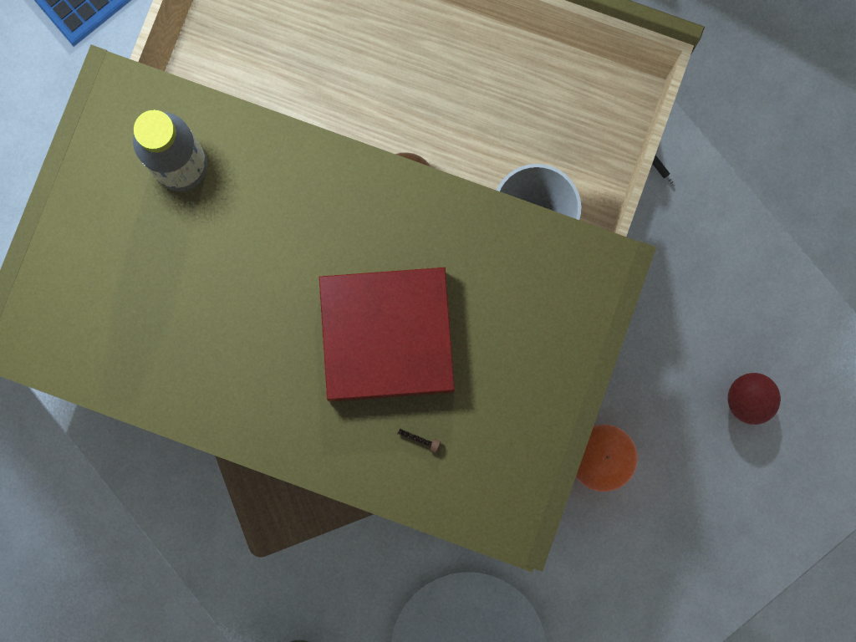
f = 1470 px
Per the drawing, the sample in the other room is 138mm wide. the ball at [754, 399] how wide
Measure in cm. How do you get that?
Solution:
Depth ≈ 158.3 cm
Edge pixels: (727, 398), (780, 398)
Span in pixels = 780 - 727 = 53 px
Real span = depth × span in pixels / focal length = 158.3 × 53 / 1470 = 5.7 cm
